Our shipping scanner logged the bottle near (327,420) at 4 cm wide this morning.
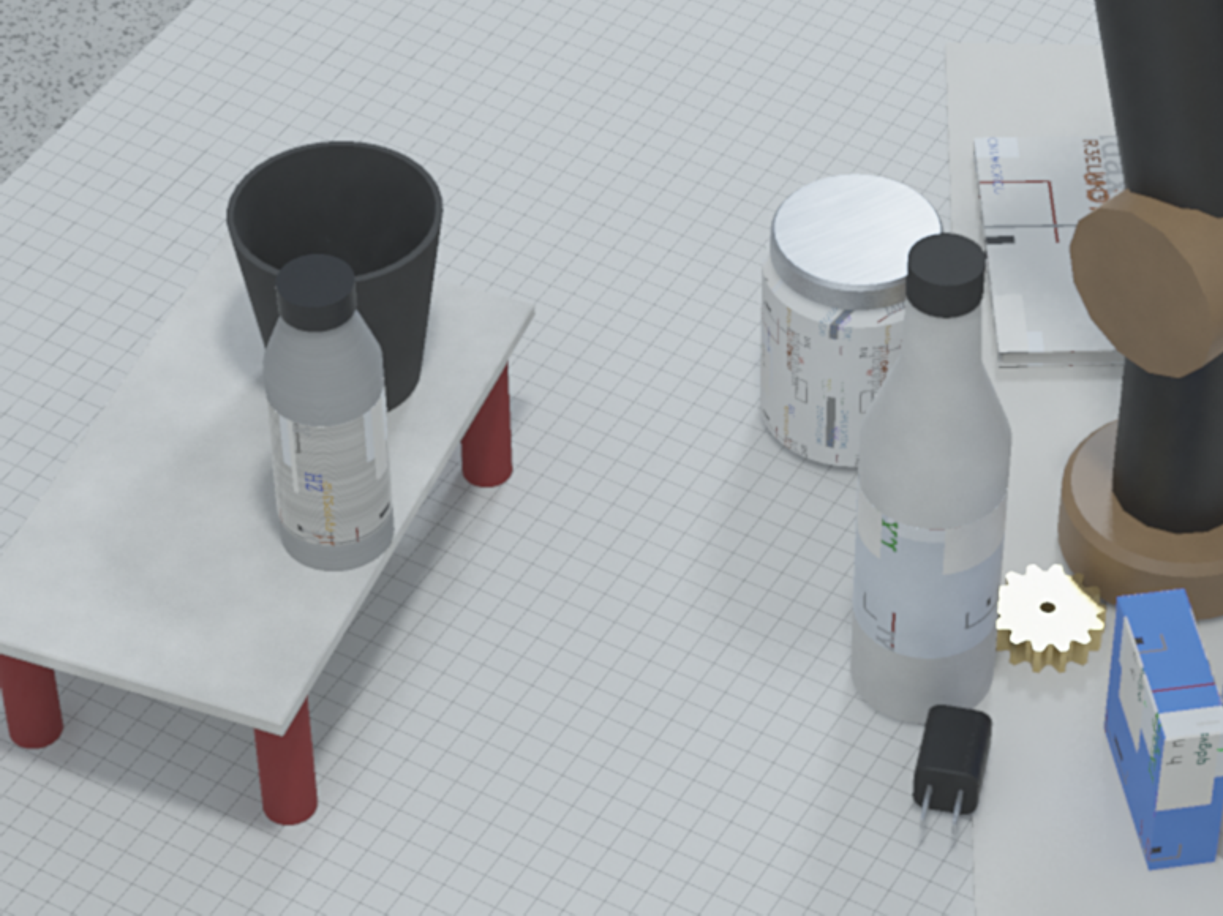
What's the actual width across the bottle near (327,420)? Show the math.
Actual size: about 4.0 cm (given)
Answer: 4.0 cm
